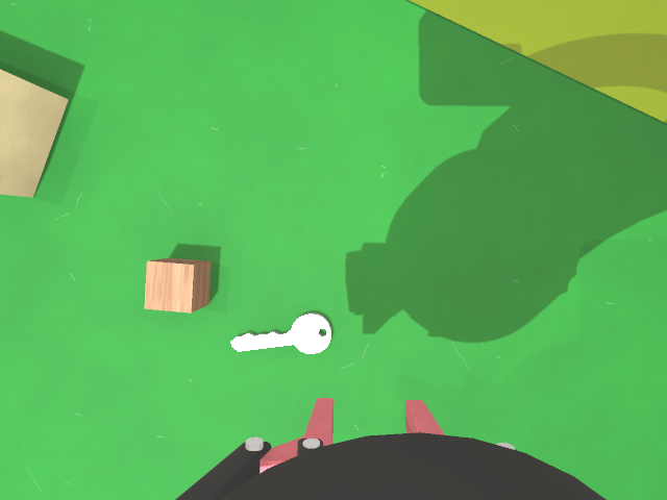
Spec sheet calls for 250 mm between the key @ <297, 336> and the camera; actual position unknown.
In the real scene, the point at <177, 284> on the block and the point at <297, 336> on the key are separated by 61 mm, point to point.
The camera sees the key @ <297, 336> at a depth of 211 mm.
